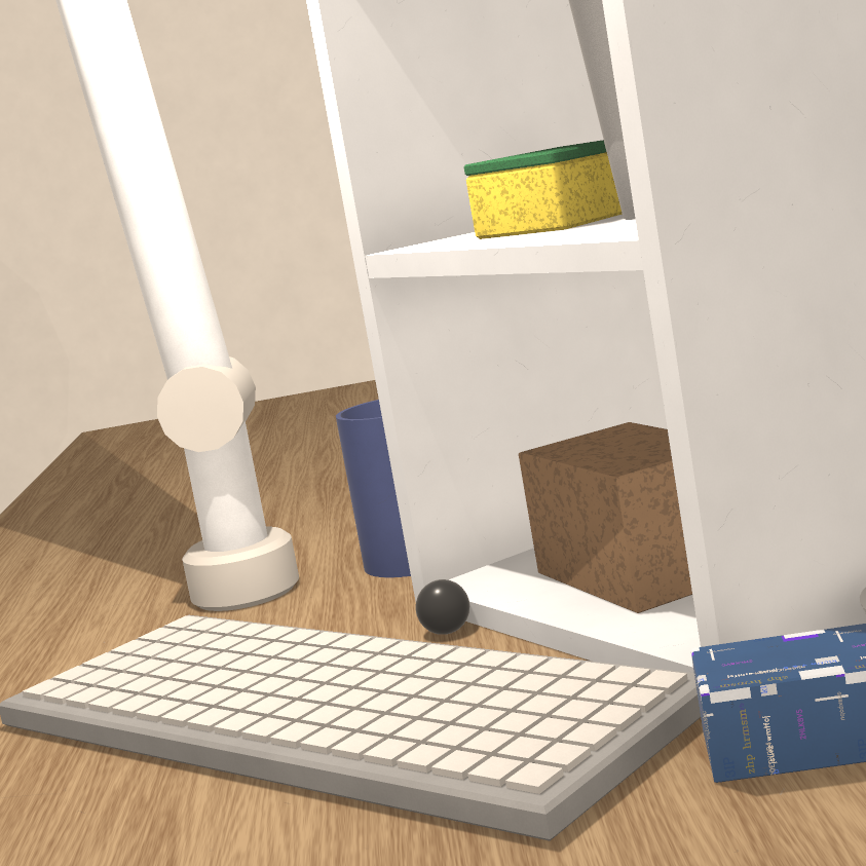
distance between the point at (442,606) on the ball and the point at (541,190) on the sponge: 23 cm
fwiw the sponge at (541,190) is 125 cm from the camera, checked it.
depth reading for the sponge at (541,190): 125 cm
